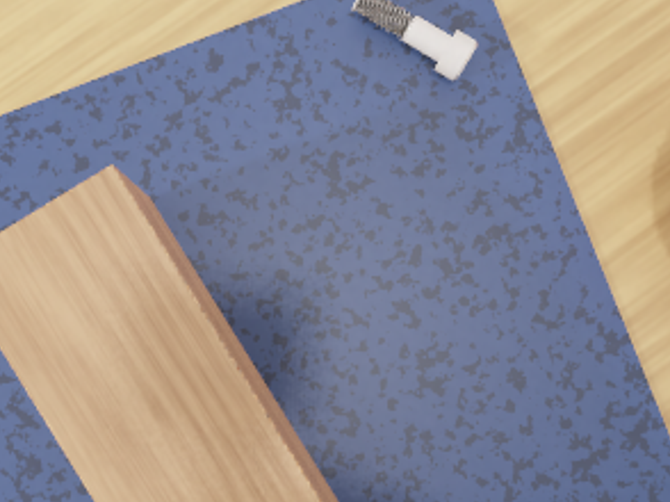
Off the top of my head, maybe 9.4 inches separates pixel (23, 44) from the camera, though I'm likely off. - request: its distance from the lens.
10.1 inches
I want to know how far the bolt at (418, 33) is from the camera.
9.8 inches
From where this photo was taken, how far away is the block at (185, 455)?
7.7 inches
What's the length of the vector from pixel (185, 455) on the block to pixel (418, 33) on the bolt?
5.2 inches
